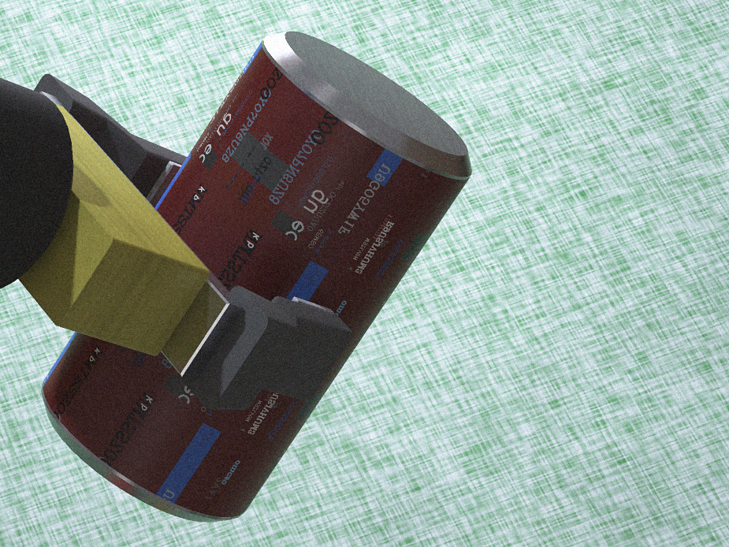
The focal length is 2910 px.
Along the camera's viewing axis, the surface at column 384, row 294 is 30 inches out.
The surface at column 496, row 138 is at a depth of 49 inches.
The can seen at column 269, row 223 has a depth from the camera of 30 inches.
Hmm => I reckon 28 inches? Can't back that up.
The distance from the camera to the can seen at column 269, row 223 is 30 inches.
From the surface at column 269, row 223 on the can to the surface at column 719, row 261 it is 19 inches.
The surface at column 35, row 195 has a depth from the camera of 27 inches.
